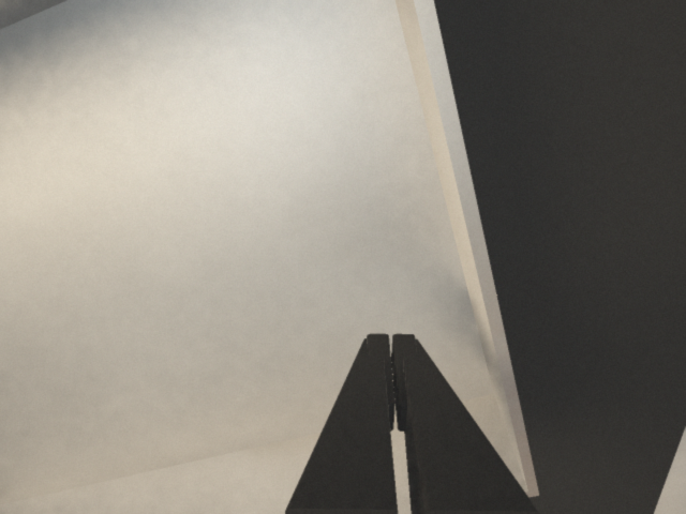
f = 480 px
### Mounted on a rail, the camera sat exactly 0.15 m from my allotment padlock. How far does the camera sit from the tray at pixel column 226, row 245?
0.163 m

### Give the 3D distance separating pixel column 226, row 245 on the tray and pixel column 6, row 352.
0.106 m

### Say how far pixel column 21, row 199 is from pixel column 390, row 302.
0.128 m

